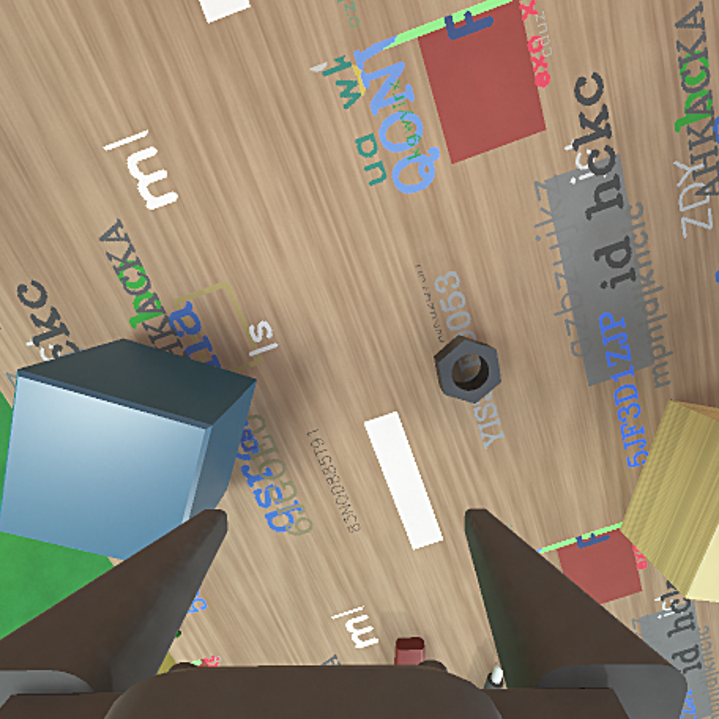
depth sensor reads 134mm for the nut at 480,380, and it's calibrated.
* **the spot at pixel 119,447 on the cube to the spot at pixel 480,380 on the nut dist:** 104mm
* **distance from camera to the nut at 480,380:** 134mm
